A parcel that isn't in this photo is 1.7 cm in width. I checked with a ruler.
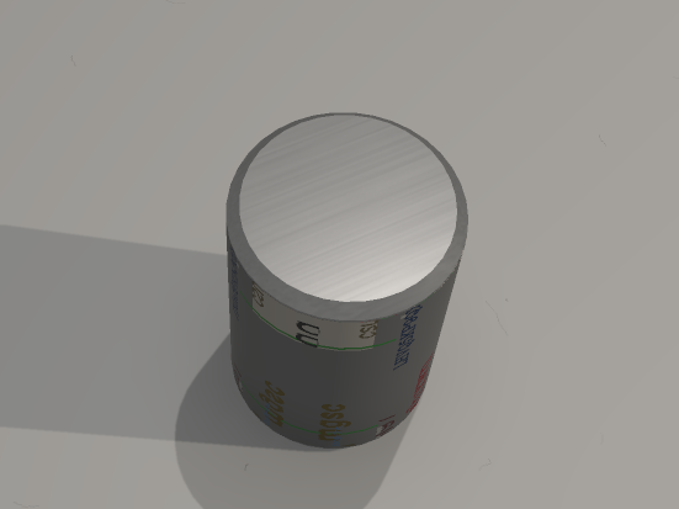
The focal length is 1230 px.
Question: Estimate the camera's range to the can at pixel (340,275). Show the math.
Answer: Physical span: about 6.9 cm
Opposite edges: (228, 280), (454, 280)
Apparent span = 454 - 228 = 226 px
Distance from the camera = focal length * physical span / apparent span = 1230 * 6.9 / 226 = 37.6 cm
